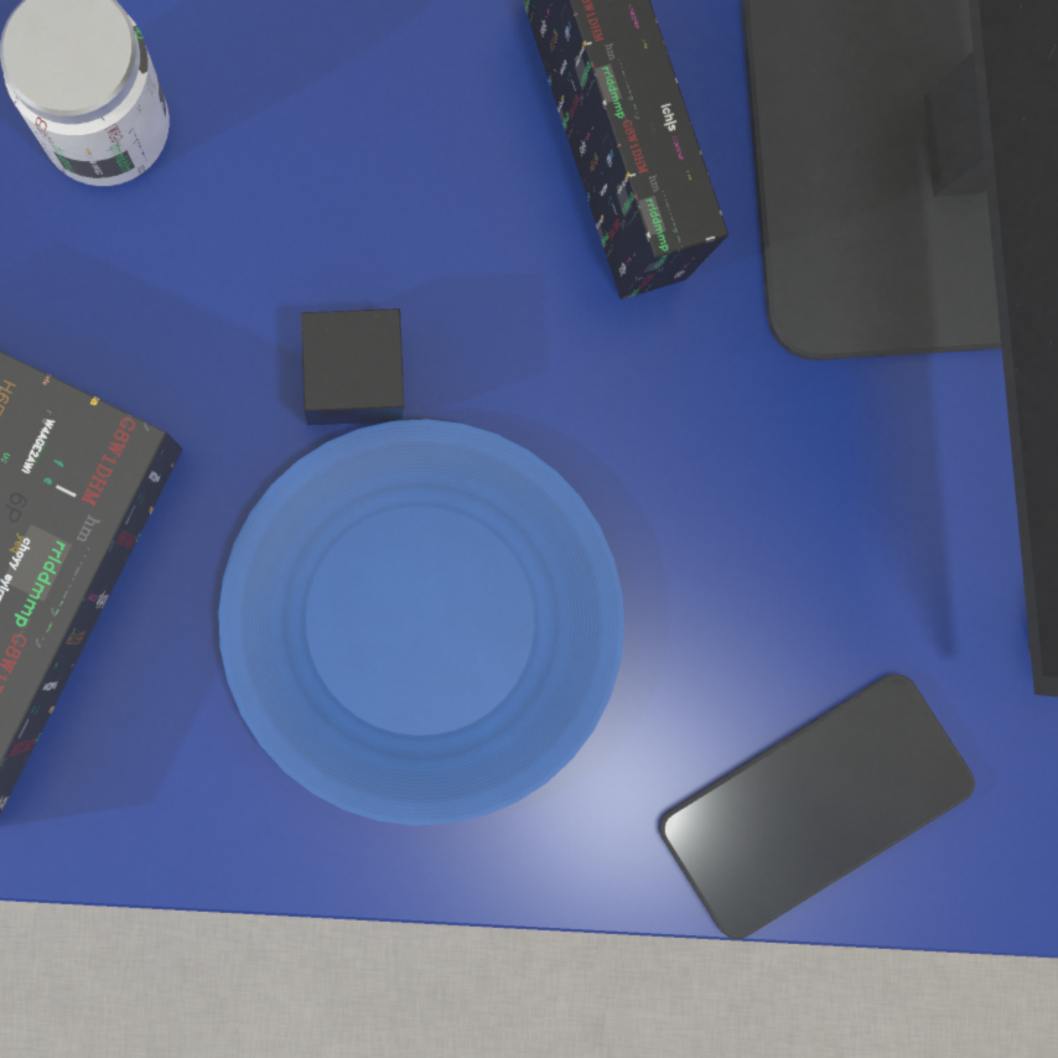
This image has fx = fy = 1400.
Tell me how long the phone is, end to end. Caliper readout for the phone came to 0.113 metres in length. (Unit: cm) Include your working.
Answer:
Physical size ≈ 11.3 cm (given)
There's nothing to calculate: the length is 11.3 cm.
